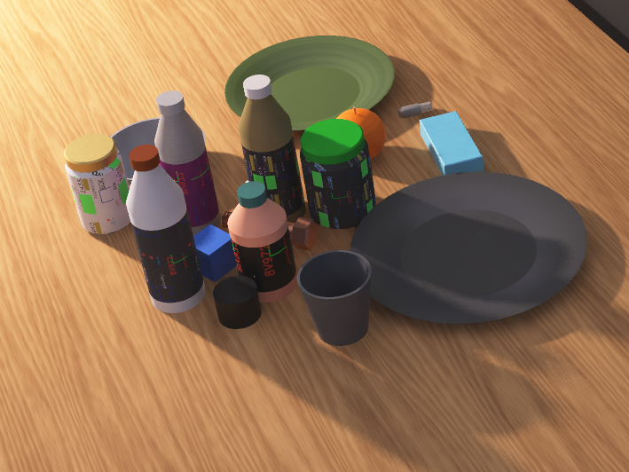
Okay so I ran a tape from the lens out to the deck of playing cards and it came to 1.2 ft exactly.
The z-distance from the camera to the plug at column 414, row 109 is 6.3 ft.
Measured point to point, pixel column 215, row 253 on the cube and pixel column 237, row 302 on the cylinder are 0.3 ft apart.
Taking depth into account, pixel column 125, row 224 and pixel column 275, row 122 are 0.8 ft apart.
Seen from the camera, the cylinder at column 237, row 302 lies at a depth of 5.4 ft.
